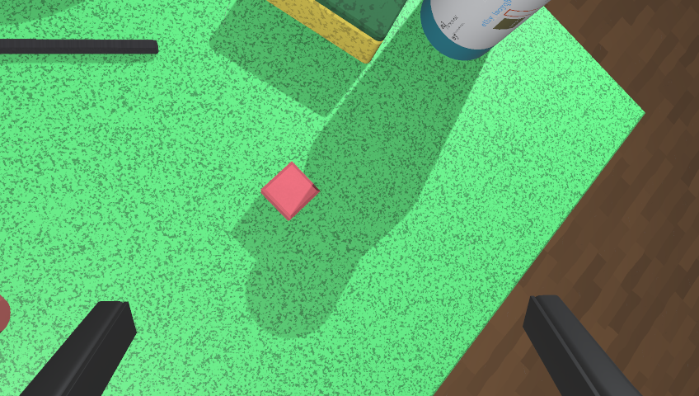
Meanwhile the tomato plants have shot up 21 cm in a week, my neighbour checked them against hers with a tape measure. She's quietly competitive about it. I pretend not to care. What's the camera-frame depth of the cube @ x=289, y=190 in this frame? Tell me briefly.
The camera depth at the cube @ x=289, y=190 is 19.7 cm.
